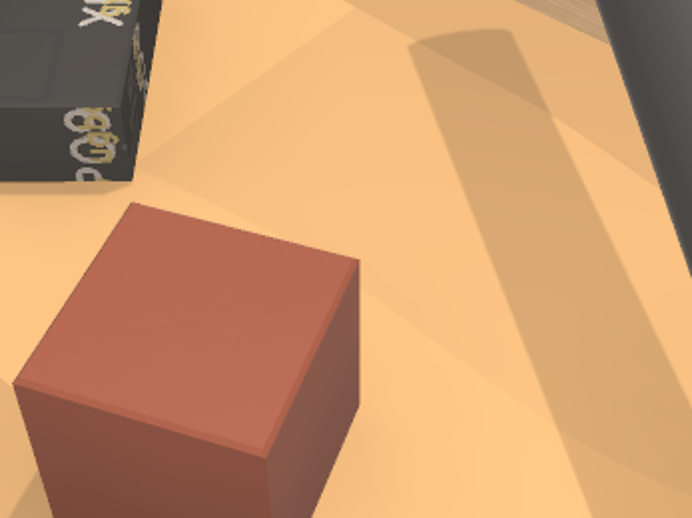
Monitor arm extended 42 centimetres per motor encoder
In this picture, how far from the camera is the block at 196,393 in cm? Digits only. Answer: 17.8
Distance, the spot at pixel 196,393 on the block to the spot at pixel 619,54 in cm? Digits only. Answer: 8.3
